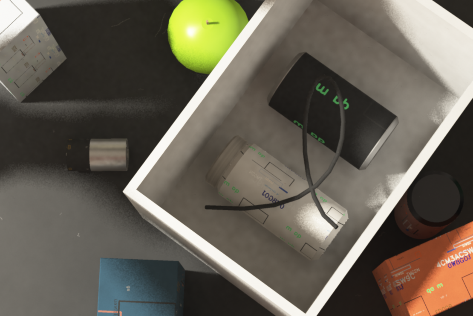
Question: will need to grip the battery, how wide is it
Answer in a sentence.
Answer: The true width of the battery is 3 centimetres.

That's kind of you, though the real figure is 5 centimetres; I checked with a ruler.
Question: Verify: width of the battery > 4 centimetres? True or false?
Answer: true

